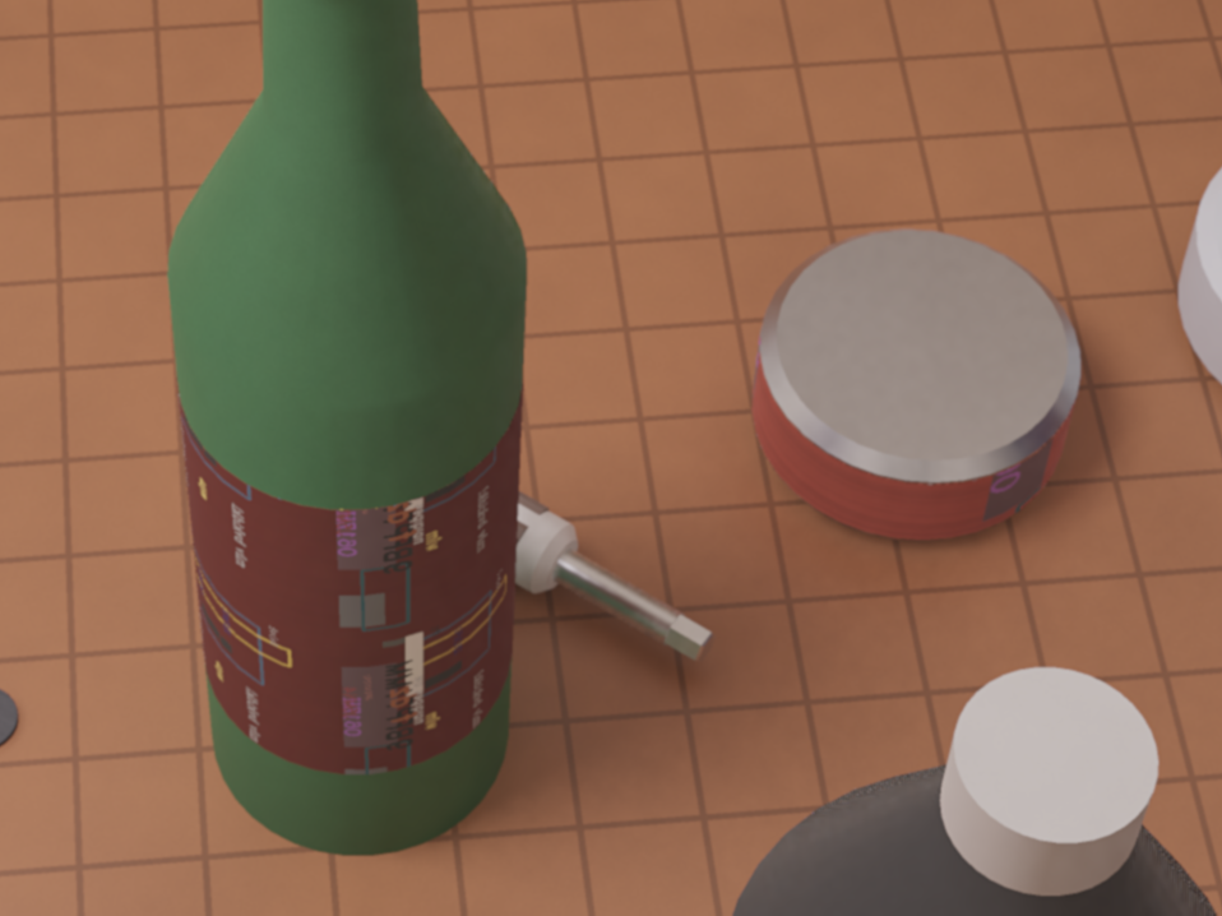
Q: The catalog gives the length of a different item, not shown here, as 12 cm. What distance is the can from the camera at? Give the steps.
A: True size ≈ 8.3 cm
Endpoints: (758, 354), (1070, 416)
Size in pixels = √((1070 - 758)² + (416 - 354)²) = 318 px
Focal length ≈ 3370 px
Depth = focal length · true size / size in pixels = 3370 · 8.3 / 318 = 88.0 cm
